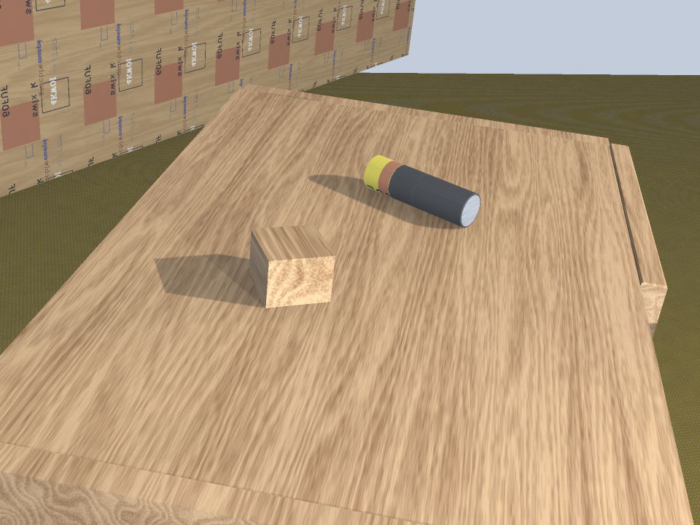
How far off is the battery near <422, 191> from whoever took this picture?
53.9 cm
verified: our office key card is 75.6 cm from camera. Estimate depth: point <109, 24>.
360.7 cm
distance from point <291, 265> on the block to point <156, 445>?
11.7 cm
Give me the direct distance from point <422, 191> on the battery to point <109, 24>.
333.3 cm
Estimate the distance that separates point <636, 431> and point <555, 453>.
4.2 cm
